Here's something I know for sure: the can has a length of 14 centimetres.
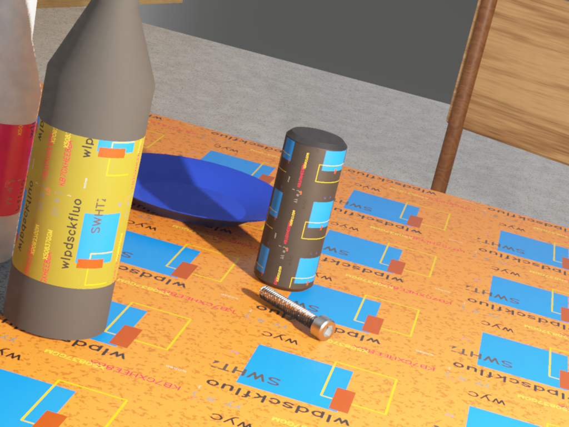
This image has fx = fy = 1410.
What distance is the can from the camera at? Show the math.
True size = 14.0 cm (given)
Edge pixels: (279, 289), (319, 129)
Size in pixels = sqrt((319 - 279)^2 + (289 - 129)^2) = 165 px
Depth = focal length * true size / size in pixels = 1410 * 14.0 / 165 = 119.6 cm
